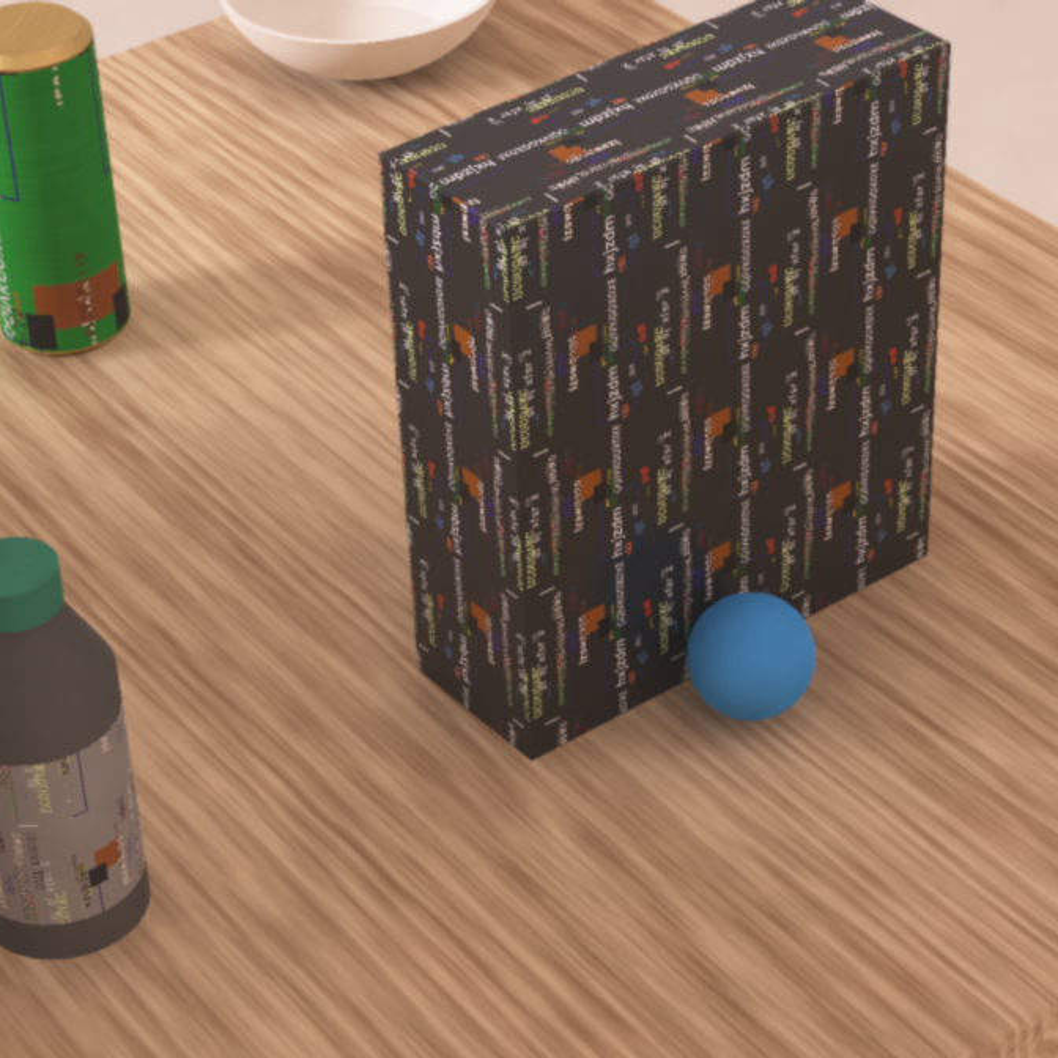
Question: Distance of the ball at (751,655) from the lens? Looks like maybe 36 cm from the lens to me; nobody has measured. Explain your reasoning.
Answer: Physical size ≈ 4.2 cm
Edge pixels: (687, 656), (814, 656)
Size in the image = 814 - 687 = 127 px
Focal length ≈ 3170 px
Distance = focal length * physical size / size in the image = 3170 * 4.2 / 127 = 104.8 cm
